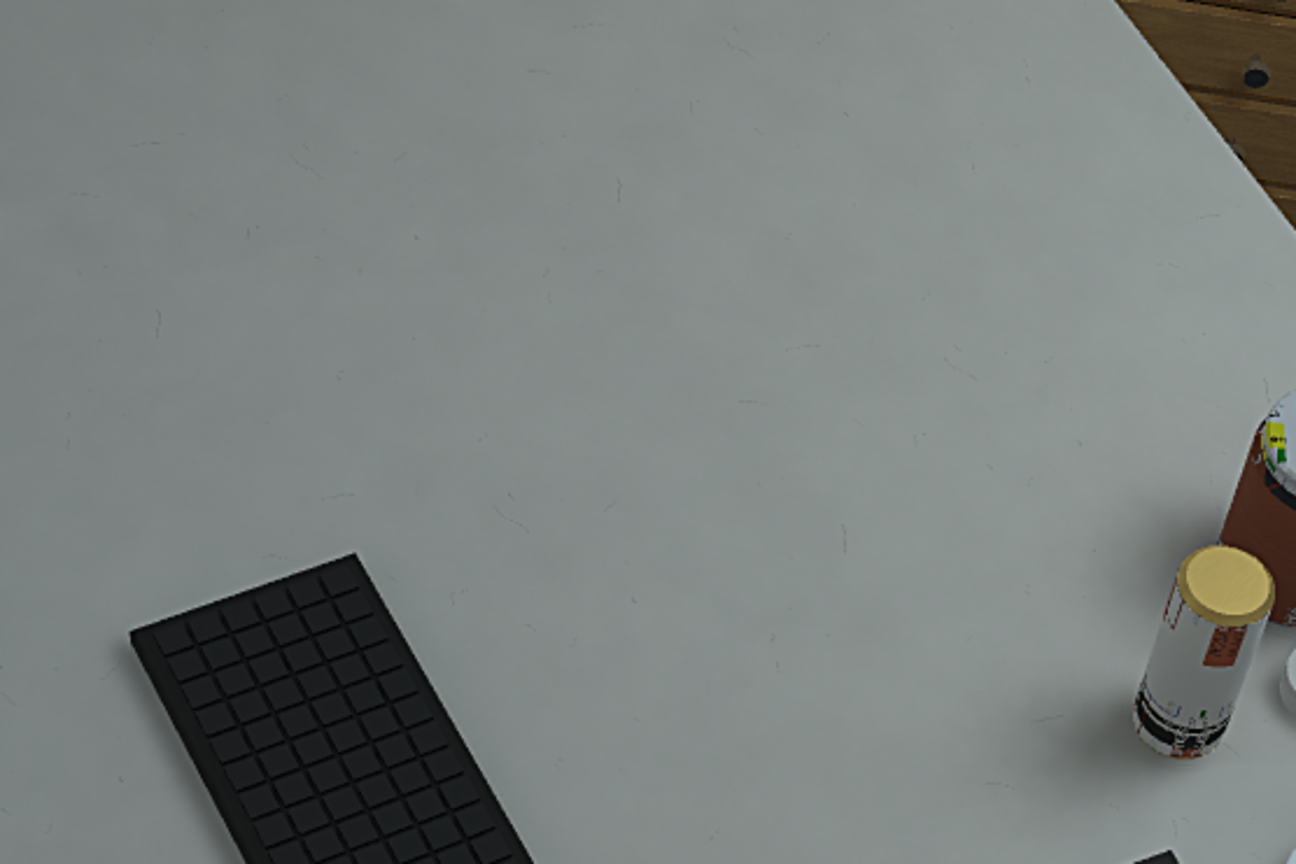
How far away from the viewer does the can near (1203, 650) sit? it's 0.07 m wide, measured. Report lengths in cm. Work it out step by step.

Actual size ≈ 7.0 cm, as given
Edge pixels: (1156, 637), (1249, 668)
Apparent size = sqrt((1249 - 1156)^2 + (668 - 637)^2) = 98 px
Focal length ≈ 3230 px
Distance = focal length * actual size / apparent size = 3230 * 7.0 / 98 = 230.7 cm
